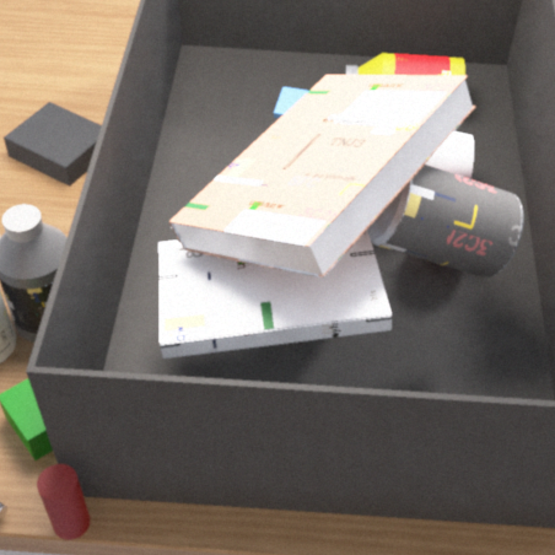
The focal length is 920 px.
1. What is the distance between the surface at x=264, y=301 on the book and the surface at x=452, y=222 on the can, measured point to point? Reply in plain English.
About 0.16m apart.
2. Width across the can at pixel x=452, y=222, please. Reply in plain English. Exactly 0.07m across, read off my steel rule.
0.07m, going by the figure you gave.
